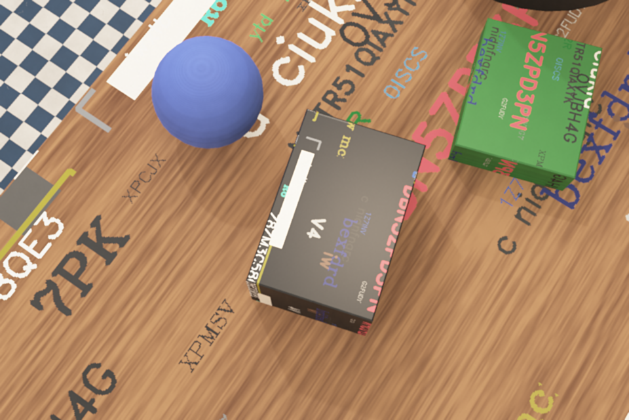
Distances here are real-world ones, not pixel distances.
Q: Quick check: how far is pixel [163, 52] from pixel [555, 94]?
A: 0.252 m.
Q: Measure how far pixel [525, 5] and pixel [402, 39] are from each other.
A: 0.085 m.
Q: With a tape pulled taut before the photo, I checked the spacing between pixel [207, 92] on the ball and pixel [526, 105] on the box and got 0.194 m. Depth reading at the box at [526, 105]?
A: 0.495 m.
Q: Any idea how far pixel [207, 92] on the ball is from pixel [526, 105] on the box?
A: 0.194 m.
